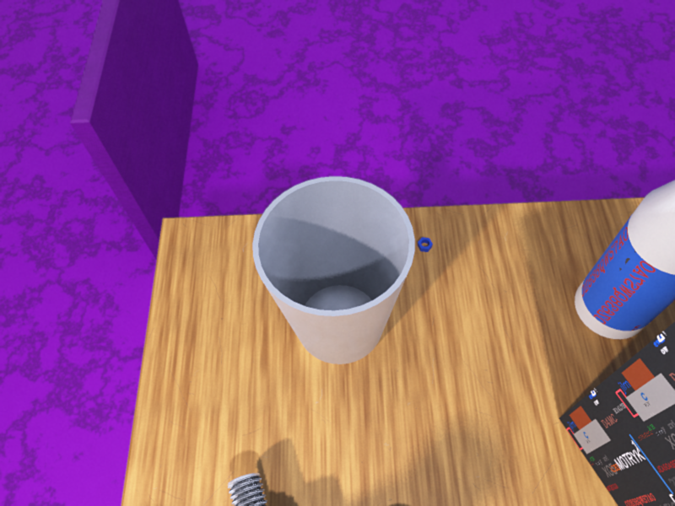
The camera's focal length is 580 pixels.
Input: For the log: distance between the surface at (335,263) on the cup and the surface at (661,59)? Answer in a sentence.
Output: The direct distance between the surface at (335,263) on the cup and the surface at (661,59) works out to 182.5 cm.
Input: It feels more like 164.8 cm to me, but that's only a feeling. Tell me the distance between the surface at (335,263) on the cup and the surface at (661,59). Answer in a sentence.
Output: The distance from the surface at (335,263) on the cup to the surface at (661,59) is 182.5 cm.
